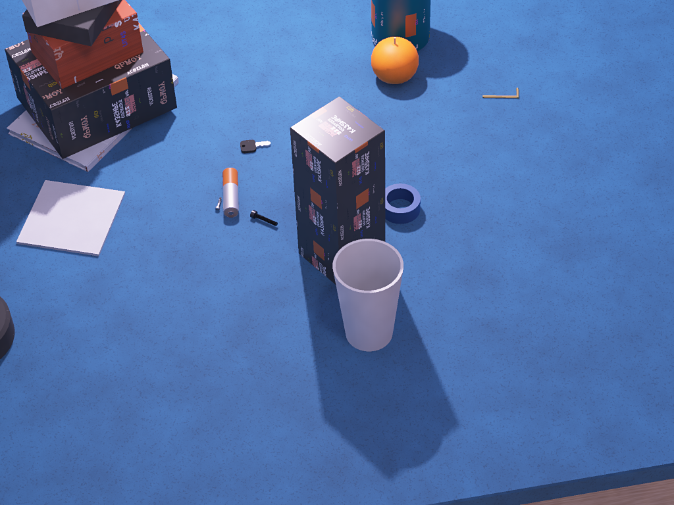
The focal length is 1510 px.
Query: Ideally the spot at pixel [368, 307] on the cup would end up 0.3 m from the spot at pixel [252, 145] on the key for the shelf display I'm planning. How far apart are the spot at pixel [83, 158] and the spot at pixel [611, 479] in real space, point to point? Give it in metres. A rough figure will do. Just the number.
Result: 0.7
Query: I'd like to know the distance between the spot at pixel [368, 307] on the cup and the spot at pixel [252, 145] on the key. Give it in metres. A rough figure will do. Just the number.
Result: 0.4
